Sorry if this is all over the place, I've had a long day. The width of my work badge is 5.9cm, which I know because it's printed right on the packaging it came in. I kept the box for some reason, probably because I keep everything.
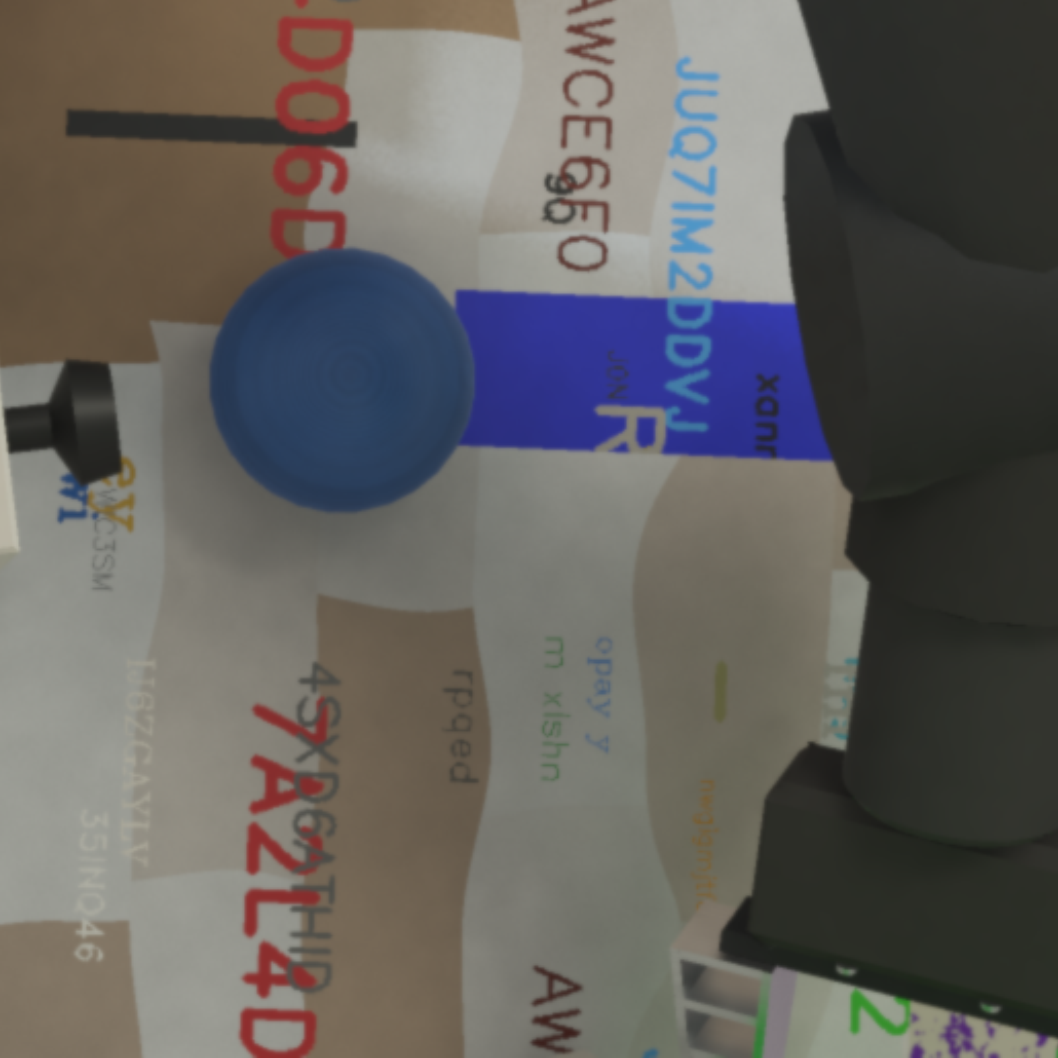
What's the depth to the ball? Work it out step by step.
True span ≈ 6.5 cm
Edges: (210, 380), (473, 380)
Span in pixels = 473 - 210 = 263 px
Focal length ≈ 5740 px
Depth = focal length · true span / span in pixels = 5740 · 6.5 / 263 = 141.9 cm
